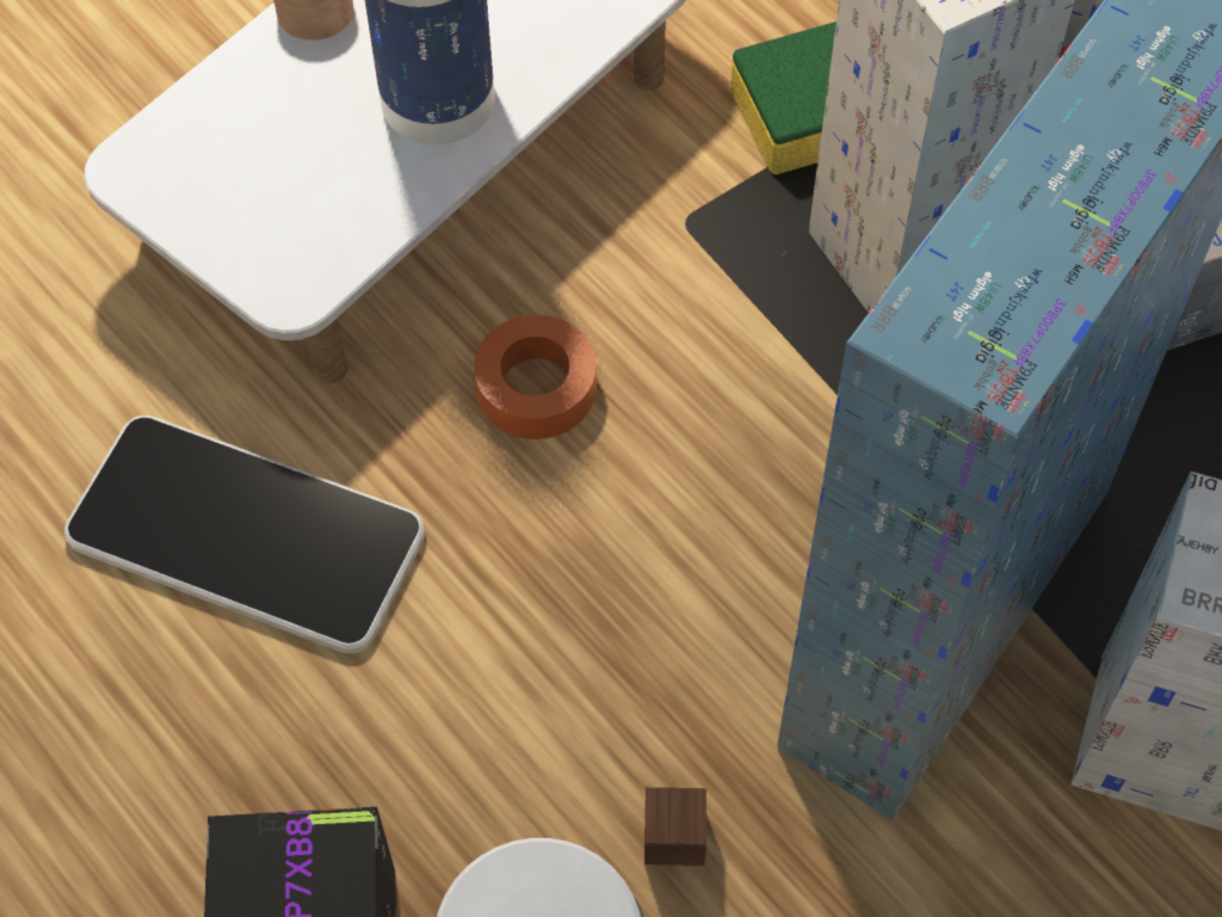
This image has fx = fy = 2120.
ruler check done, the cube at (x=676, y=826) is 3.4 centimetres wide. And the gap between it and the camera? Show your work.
True span ~ 3.4 cm, as given
Endpoints: (645, 826), (705, 826)
Apparent span = 705 - 645 = 60 px
Depth = focal length * true span / apparent span = 2120 * 3.4 / 60 = 120.1 cm
